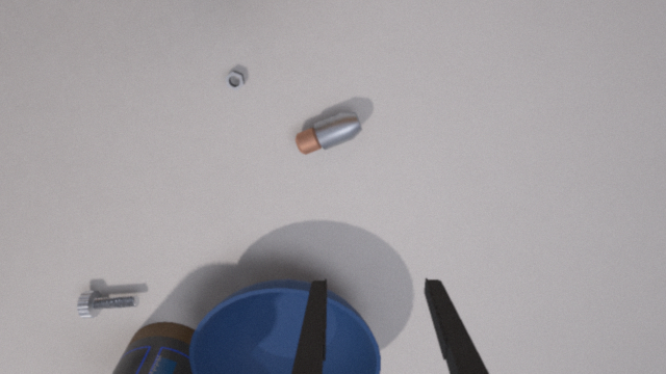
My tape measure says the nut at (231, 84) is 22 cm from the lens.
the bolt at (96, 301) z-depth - 27 cm
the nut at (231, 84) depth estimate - 22 cm
